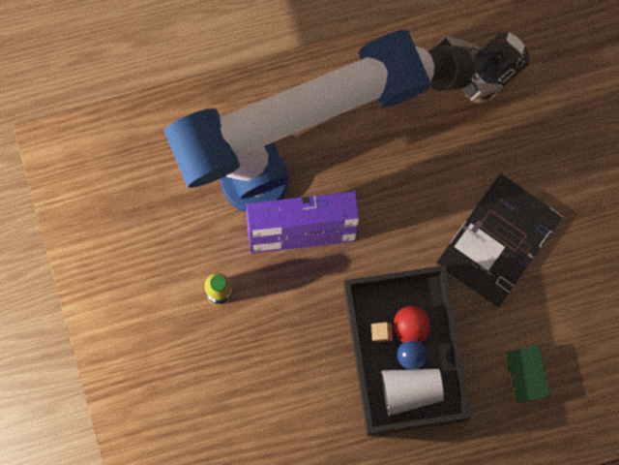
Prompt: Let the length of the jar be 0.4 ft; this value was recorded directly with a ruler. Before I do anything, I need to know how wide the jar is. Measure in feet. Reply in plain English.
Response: 0.3 ft

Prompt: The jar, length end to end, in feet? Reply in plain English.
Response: That's given as 0.4 ft.

